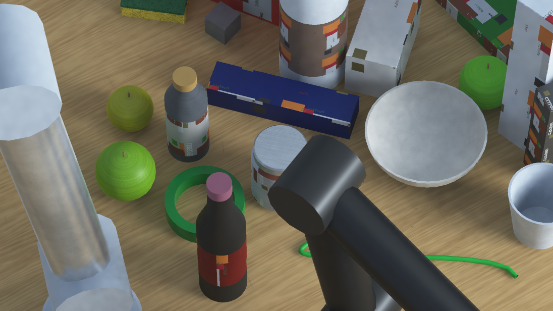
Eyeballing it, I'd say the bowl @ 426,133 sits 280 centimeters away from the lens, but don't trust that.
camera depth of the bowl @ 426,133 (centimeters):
295
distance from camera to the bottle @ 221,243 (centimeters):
270
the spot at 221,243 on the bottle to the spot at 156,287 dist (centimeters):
17
